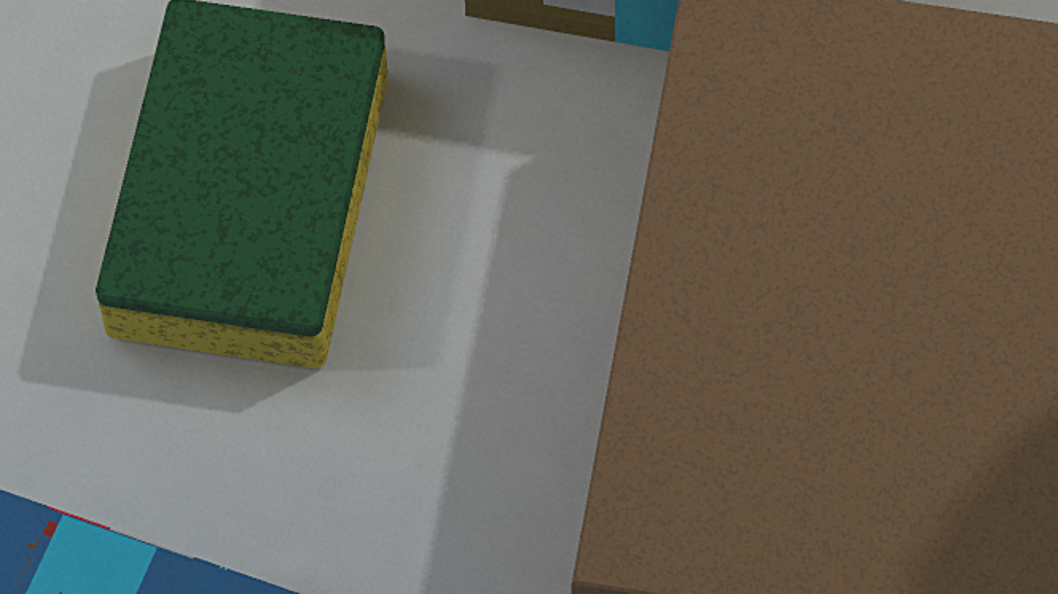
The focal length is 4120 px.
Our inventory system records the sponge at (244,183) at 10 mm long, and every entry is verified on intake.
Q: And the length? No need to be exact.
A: About 10 centimetres, going by the photo. Is 10 mm a typo?
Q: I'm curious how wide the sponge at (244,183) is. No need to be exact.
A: 6 centimetres.
